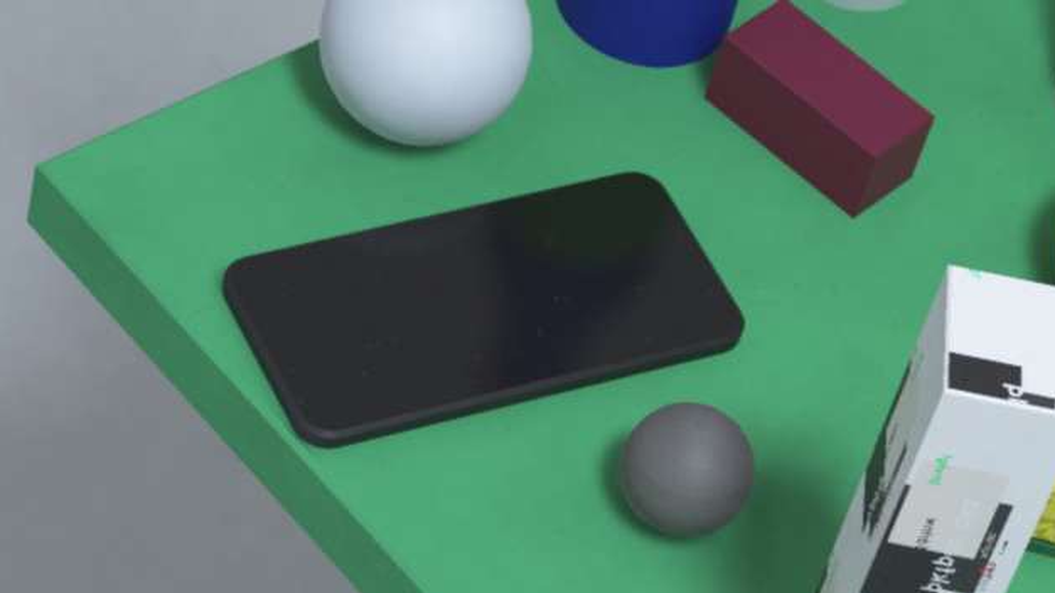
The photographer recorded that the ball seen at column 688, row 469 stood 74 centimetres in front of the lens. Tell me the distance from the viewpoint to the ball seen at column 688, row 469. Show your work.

Depth ~ 74.0 cm (from the question)
Answer: 74.0 cm
